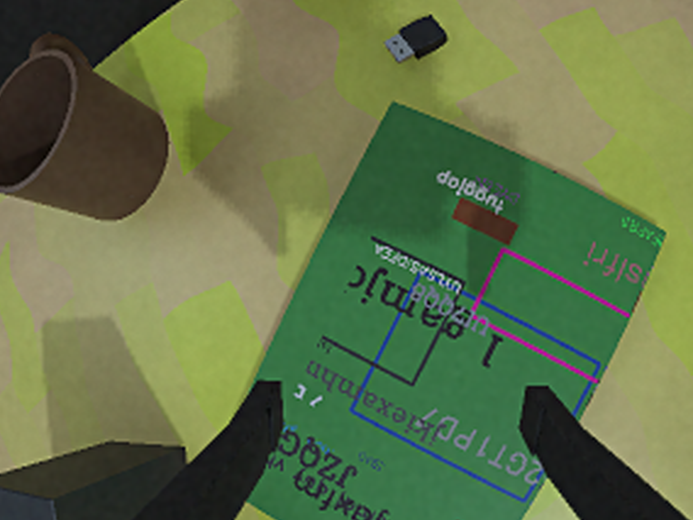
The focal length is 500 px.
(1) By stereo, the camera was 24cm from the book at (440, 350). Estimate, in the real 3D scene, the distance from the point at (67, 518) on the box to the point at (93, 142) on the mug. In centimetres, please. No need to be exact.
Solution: 19cm
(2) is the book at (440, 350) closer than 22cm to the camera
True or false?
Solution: False
